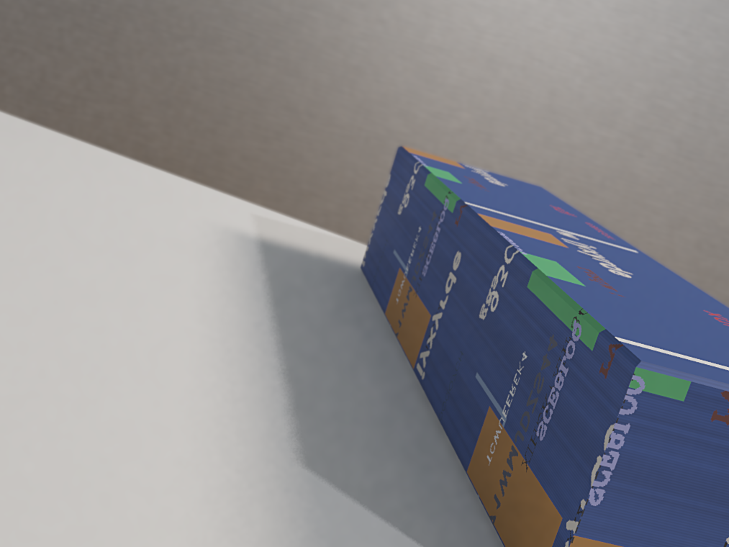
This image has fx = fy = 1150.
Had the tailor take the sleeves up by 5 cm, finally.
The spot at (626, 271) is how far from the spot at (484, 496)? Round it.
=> ~6 cm
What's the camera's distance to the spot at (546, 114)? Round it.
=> The spot at (546, 114) sits about 293 cm away.
